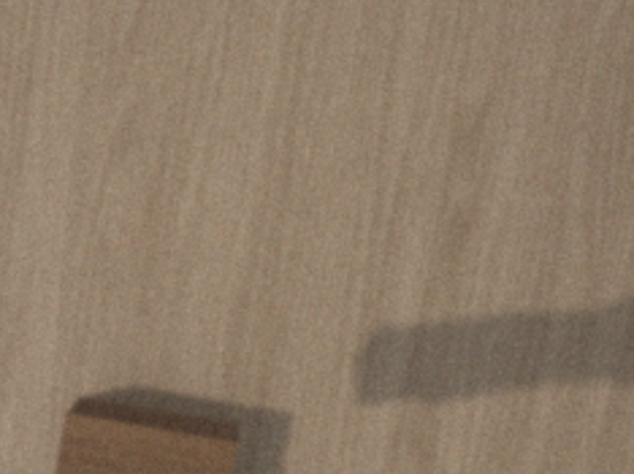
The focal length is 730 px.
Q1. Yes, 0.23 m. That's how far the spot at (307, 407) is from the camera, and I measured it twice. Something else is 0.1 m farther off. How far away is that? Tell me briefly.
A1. Going by the figure you gave, it's 0.33 m.

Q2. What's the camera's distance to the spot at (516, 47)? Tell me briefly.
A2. It's 0.233 m away.

